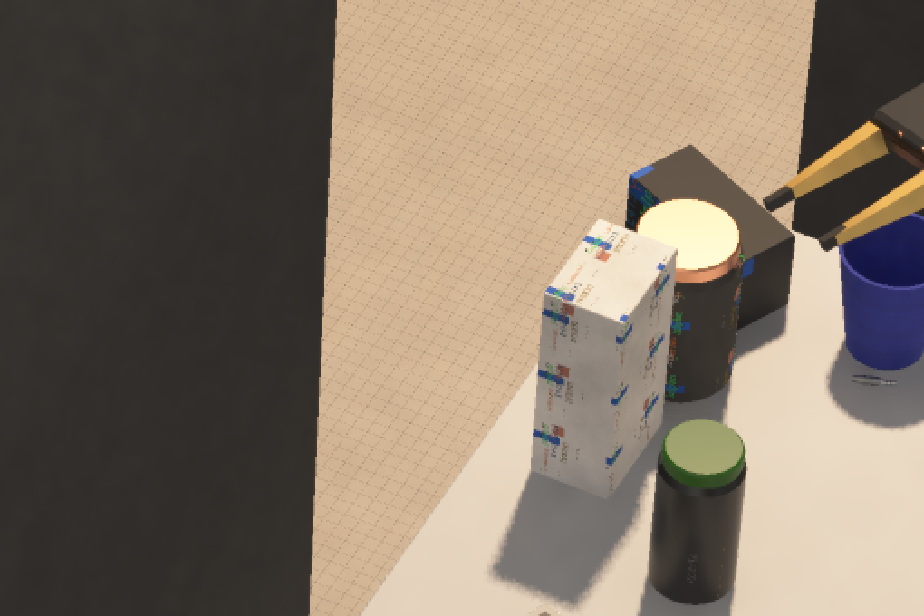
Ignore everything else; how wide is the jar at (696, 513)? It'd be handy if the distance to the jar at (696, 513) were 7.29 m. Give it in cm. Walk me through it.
Depth ≈ 552.5 cm
Endpoints: (653, 508), (741, 516)
Size in pixels = √((741 - 653)² + (516 - 508)²) = 88 px
Focal length ≈ 7410 px
Physical size = depth · size in pixels / focal length = 552.5 · 88 / 7410 = 6.6 cm
